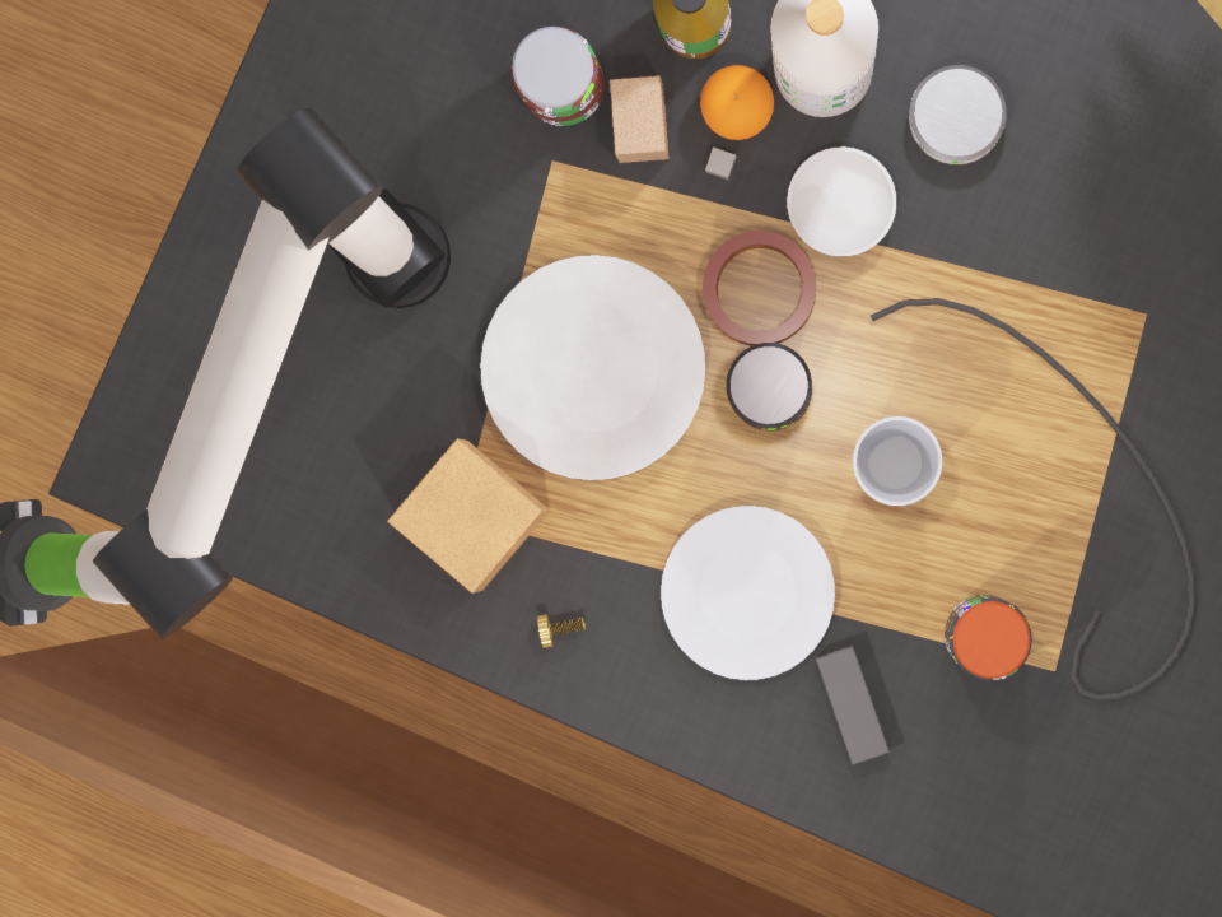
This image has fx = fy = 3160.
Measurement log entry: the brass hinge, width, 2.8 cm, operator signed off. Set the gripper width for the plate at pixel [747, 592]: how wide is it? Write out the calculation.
Distance from the camera ~ 279.6 cm
Edge pixels: (686, 653), (809, 531)
Apparent size = sqrt((809 - 686)**2 + (653 - 531)**2) = 173 px
Actual size = distance from the camera * apparent size / focal length = 279.6 * 173 / 3160 = 15.3 cm
